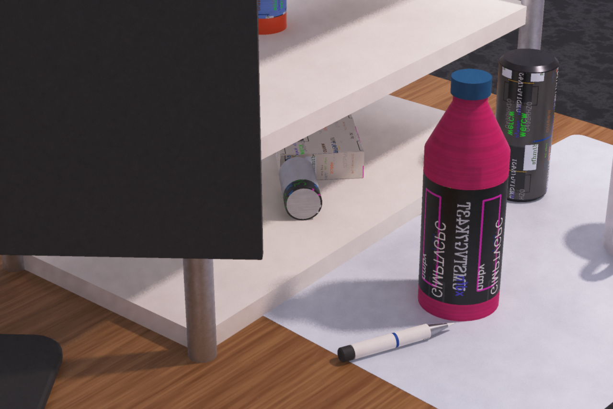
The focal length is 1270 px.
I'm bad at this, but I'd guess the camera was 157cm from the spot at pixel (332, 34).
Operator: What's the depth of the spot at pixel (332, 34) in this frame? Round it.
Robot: 114cm
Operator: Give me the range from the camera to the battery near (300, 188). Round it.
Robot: 110cm
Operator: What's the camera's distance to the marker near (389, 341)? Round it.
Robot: 96cm
